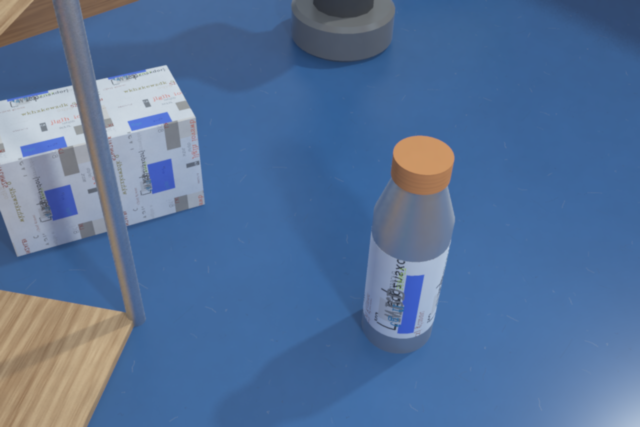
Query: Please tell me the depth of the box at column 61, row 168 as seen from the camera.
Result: around 47 cm
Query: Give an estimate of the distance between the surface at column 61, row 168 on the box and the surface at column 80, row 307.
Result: around 9 cm
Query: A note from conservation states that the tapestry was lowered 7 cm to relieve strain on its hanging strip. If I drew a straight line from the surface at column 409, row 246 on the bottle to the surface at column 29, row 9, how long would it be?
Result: around 192 cm
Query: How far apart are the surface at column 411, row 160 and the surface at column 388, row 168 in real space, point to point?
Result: around 20 cm
